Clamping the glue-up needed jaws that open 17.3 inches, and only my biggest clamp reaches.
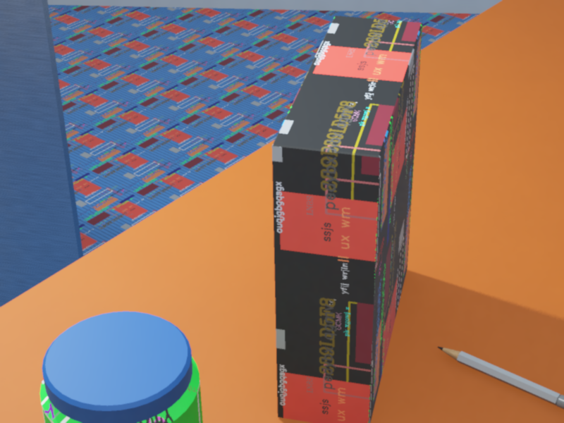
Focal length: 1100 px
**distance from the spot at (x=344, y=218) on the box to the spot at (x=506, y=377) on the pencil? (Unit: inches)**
Roughly 7.9 inches

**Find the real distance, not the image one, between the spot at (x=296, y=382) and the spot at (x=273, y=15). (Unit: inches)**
Roughly 108.8 inches

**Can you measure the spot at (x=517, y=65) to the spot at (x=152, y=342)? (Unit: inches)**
Roughly 26.5 inches

